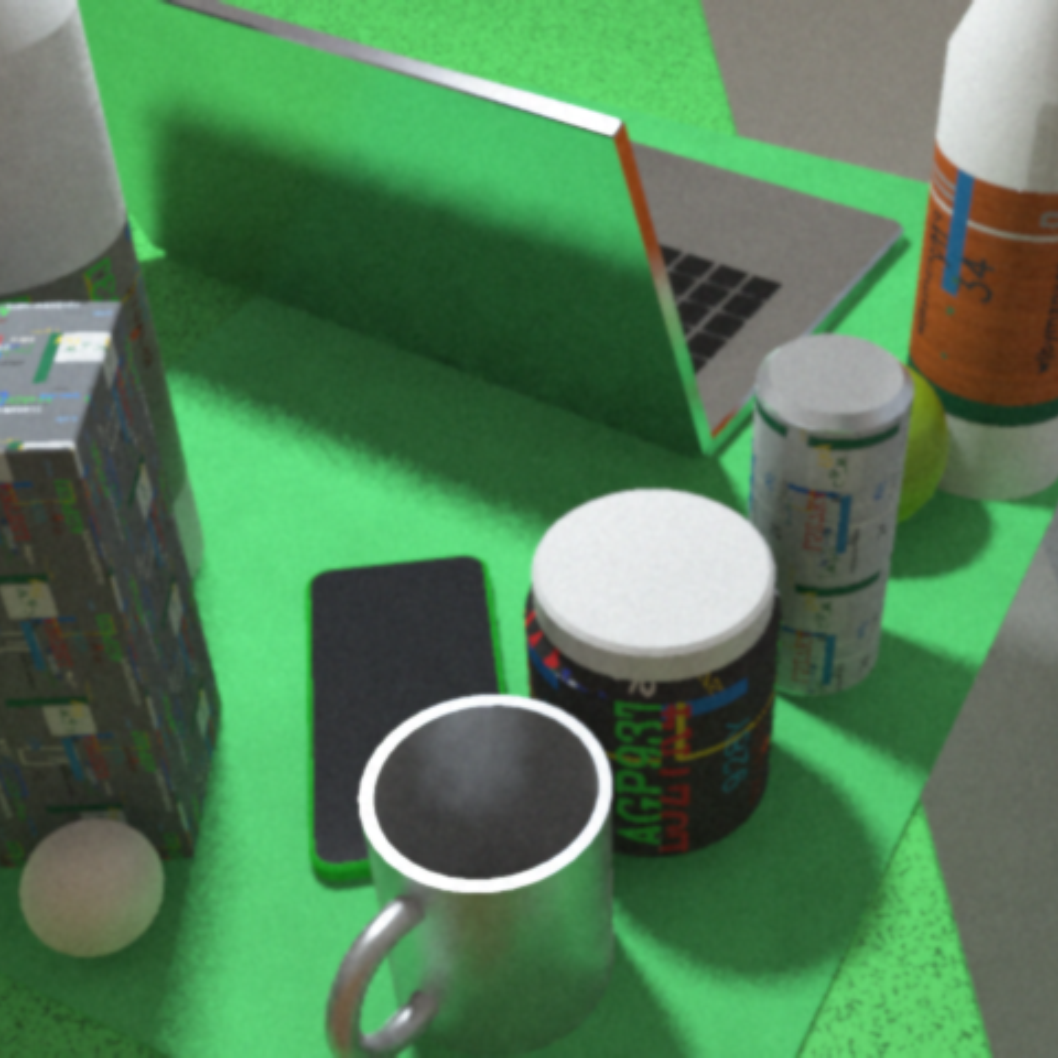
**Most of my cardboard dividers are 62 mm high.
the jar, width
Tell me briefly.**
Something like 80 mm.

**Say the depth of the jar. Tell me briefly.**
About 492 mm.

